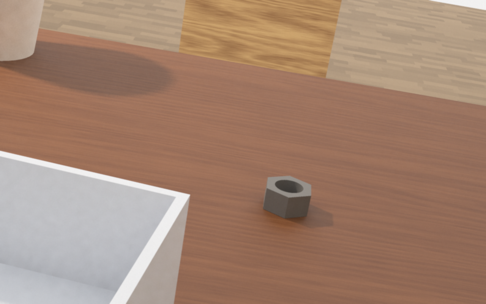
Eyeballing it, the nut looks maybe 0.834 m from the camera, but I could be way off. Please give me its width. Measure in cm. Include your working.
Depth ≈ 49.8 cm
Endpoints: (265, 193), (309, 201)
Span in the image = √((309 - 265)² + (201 - 193)²) = 45 px
Focal length ≈ 880 px
Real span = depth · span in the image / focal length = 49.8 · 45 / 880 = 2.5 cm
